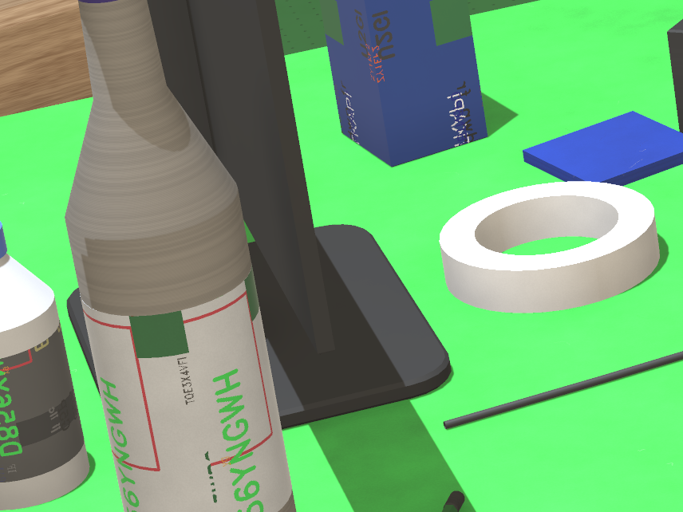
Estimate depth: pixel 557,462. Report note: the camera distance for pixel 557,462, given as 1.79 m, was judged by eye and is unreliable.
Around 1.65 m.
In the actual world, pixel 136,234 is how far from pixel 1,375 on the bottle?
Around 0.2 m.
